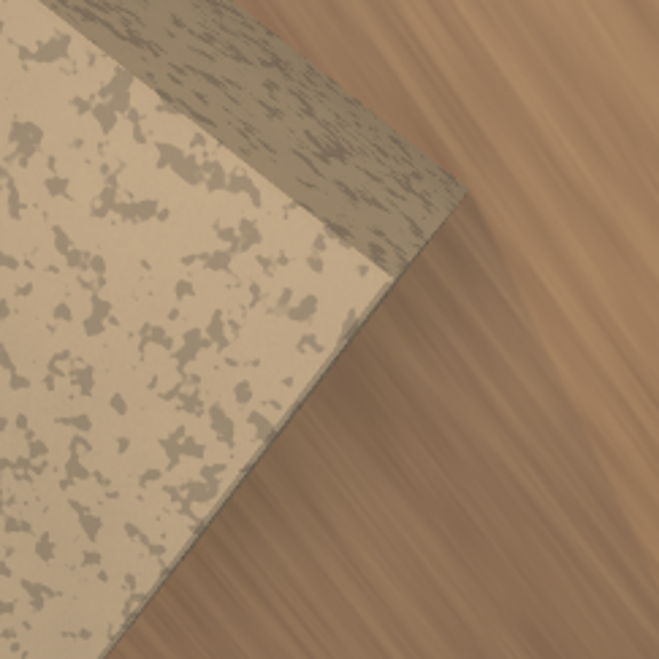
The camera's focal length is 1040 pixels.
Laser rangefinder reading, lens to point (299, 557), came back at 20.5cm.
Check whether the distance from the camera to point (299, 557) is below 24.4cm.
Yes.
